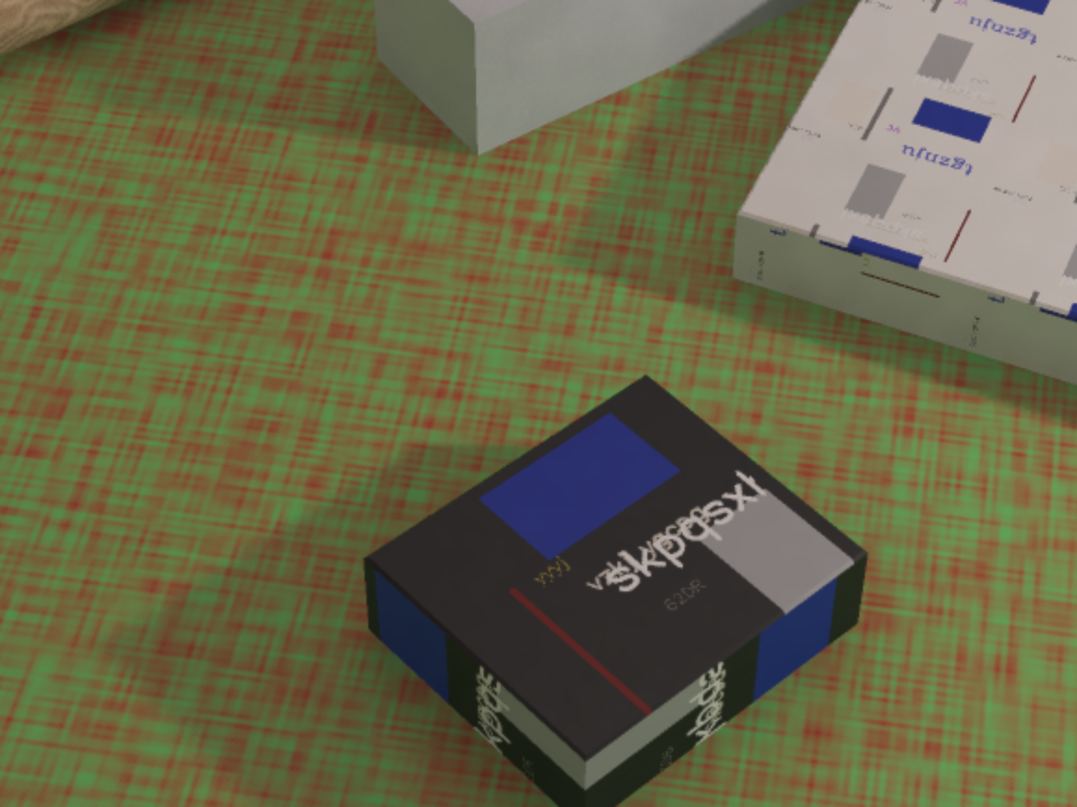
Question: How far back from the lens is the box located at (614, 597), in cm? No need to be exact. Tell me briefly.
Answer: I'd estimate 54 cm.

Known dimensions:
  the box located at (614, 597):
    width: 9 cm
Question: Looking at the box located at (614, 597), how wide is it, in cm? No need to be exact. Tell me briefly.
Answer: Based on your figure, 9 cm.

